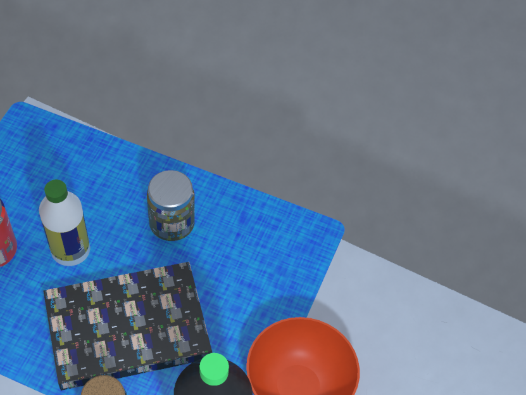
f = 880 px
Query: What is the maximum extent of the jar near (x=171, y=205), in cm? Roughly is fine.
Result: 11cm
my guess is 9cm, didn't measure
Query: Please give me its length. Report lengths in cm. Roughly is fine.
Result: 11cm
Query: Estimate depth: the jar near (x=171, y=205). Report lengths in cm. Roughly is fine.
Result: 126cm
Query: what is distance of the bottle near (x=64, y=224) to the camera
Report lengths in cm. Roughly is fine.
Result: 122cm
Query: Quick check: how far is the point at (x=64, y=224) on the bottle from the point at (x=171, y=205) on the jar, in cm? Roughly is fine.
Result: 15cm
